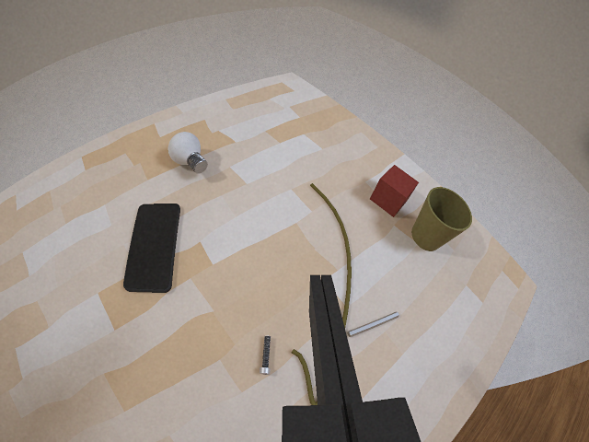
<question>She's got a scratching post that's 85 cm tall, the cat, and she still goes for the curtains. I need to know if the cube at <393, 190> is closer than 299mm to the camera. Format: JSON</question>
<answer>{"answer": false}</answer>
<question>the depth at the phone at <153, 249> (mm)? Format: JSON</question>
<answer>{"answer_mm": 366}</answer>
